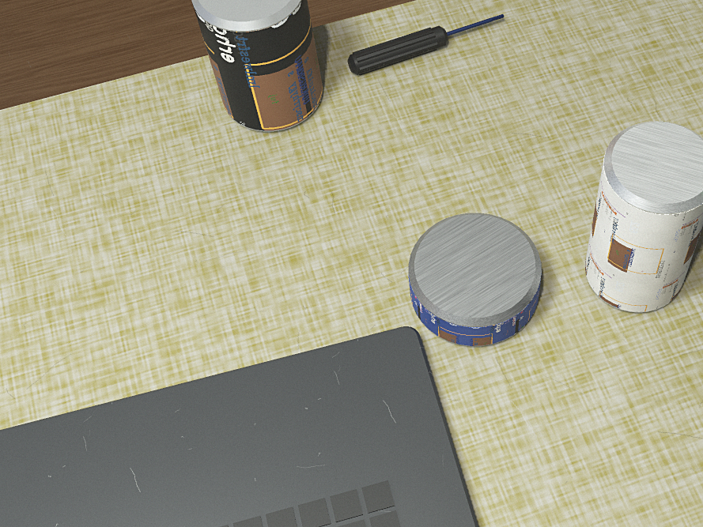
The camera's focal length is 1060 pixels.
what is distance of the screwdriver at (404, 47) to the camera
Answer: 79.1 cm
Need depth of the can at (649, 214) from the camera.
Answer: 59.3 cm
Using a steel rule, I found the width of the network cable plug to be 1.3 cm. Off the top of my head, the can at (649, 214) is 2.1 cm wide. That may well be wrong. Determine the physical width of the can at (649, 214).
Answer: 6.3 cm
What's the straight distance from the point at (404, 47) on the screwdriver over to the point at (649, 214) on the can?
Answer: 28.4 cm
